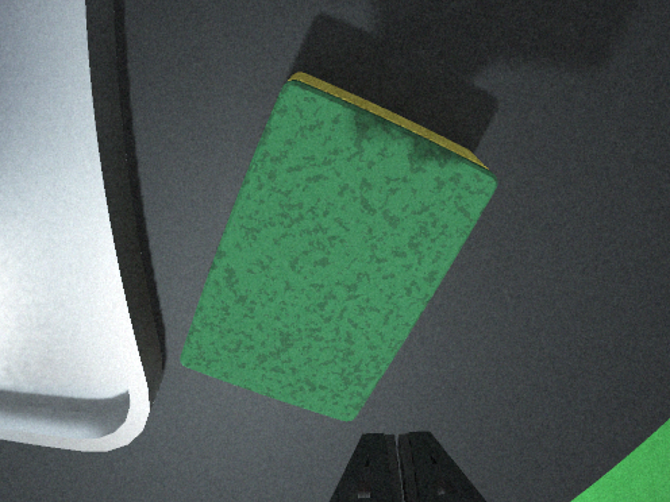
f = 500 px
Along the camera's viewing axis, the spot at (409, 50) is 14.6 centimetres out.
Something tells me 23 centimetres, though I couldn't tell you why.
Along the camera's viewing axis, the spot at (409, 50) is 14.6 centimetres out.
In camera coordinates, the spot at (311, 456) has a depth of 22 centimetres.
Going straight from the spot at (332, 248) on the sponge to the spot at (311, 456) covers 12.5 centimetres.
